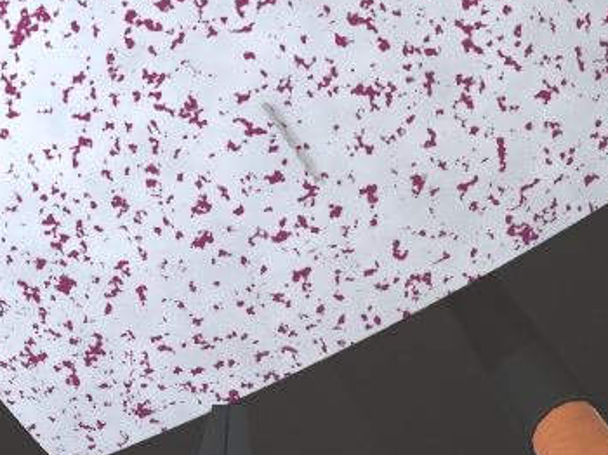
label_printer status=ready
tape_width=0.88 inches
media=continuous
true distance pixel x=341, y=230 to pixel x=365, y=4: 7 inches
